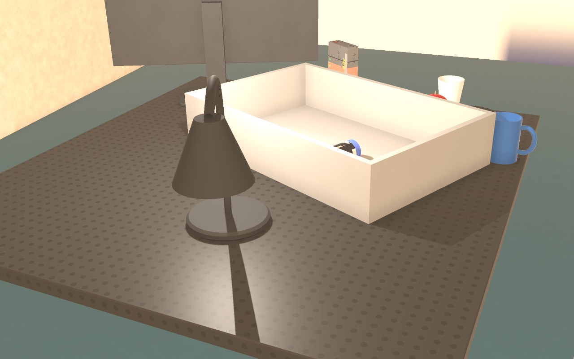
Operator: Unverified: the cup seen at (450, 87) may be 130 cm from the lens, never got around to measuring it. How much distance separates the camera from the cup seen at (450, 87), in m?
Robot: 1.71 meters
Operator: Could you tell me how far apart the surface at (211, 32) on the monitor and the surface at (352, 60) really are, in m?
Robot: 0.404 meters
